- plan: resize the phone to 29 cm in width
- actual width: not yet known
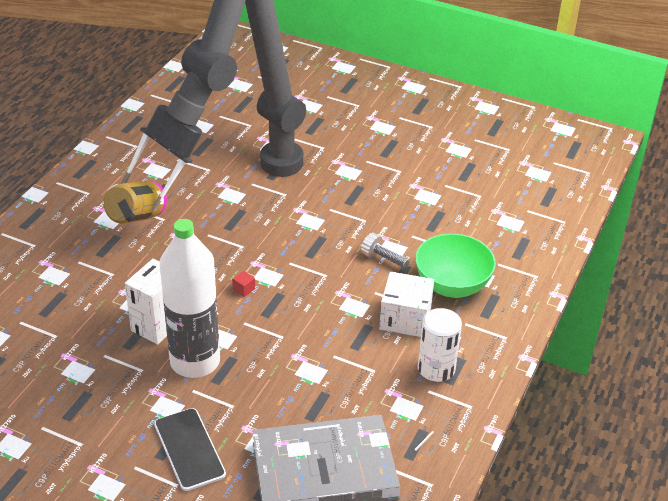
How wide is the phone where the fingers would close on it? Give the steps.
Distance ≈ 183.3 cm
Edges: (168, 458), (210, 440)
Size in the image = √((210 − 168)² + (458 − 440)²) = 46 px
Focal length ≈ 1130 px
Real size = distance × size in the image / focal length = 183.3 × 46 / 1130 = 7.5 cm
